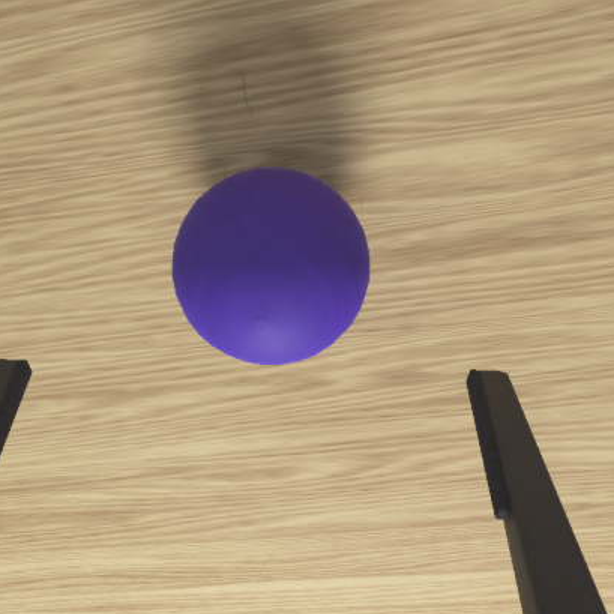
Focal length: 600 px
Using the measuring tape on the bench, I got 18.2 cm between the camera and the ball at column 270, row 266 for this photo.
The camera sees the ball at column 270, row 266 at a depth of 18.2 cm.
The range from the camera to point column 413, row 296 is 26.5 cm.
